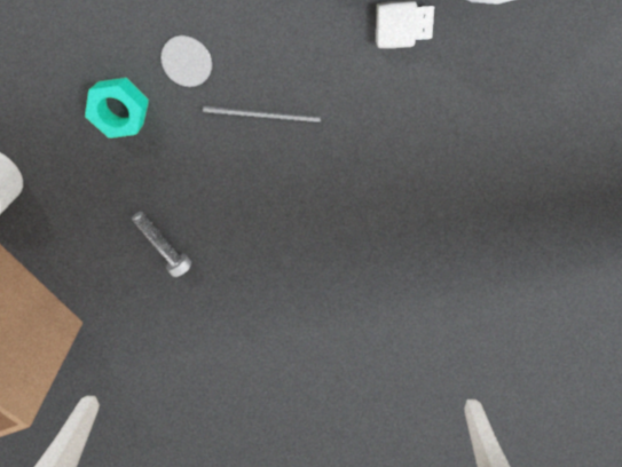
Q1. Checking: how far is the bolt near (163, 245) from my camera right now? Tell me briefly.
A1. 290 mm, roughly.

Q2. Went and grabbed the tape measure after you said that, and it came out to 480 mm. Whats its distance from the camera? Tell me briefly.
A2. 480 mm from the camera.

